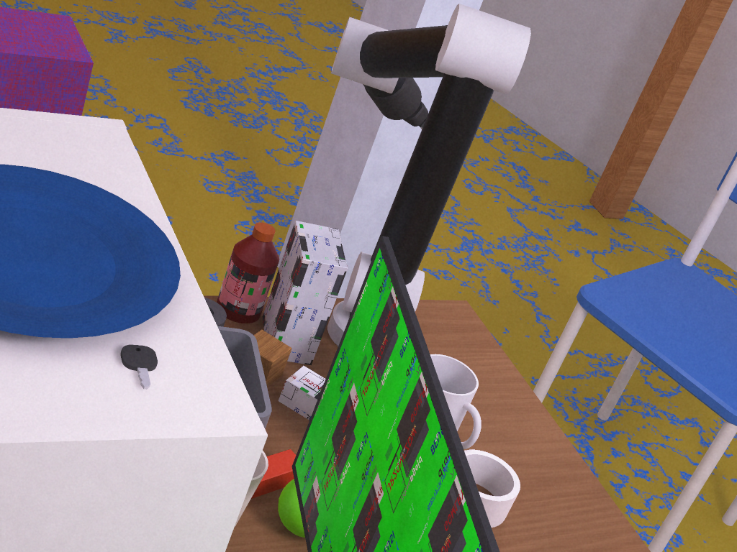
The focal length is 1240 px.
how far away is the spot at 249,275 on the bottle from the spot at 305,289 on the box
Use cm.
10.5 cm.

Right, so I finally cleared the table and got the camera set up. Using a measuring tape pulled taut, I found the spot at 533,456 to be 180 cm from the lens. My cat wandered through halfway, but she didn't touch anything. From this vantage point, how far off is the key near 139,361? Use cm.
90.4 cm.

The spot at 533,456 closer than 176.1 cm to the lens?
No.

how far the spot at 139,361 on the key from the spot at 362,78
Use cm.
107.8 cm.

